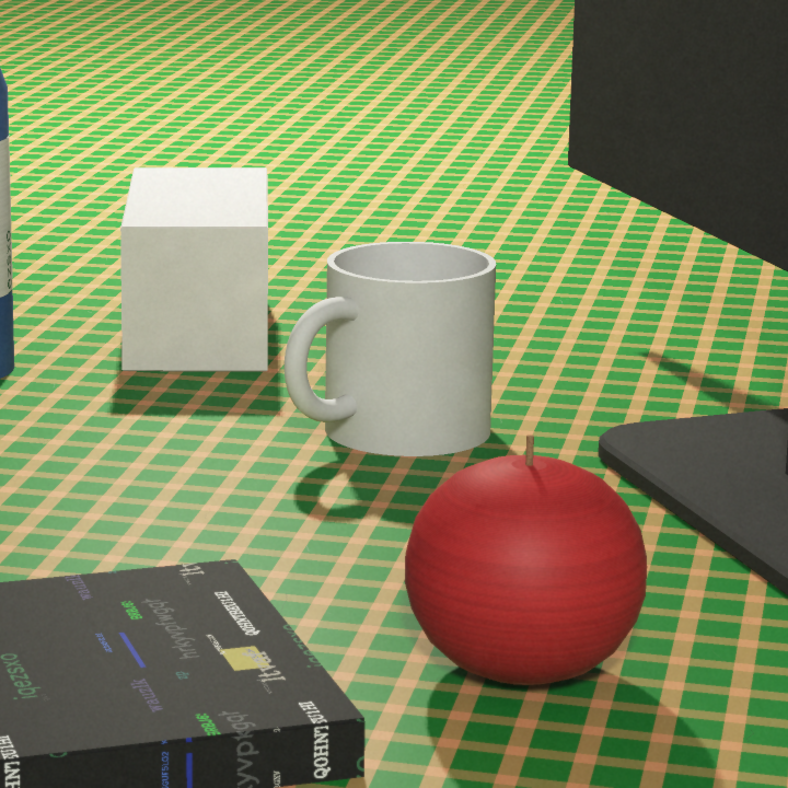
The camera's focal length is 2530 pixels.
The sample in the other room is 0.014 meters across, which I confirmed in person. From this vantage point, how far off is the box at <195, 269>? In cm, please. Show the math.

Actual size ≈ 7.0 cm
Opposite edges: (122, 269), (267, 269)
Apparent size = 267 − 122 = 145 px
Depth = focal length × actual size / apparent size = 2530 × 7.0 / 145 = 122.1 cm
